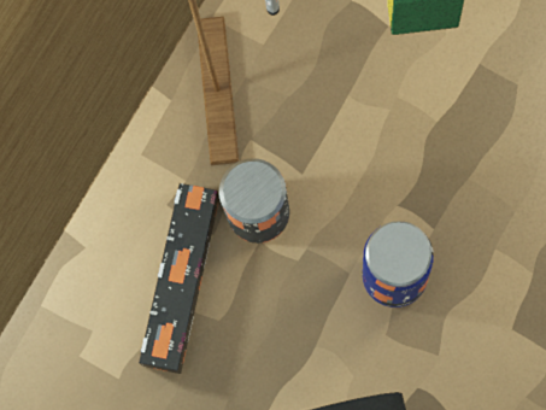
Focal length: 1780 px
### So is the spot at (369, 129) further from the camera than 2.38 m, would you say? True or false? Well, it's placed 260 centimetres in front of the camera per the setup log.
True.

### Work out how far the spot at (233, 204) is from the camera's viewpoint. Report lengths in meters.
The depth is 2.42 m.

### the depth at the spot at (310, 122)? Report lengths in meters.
That's 2.61 m.

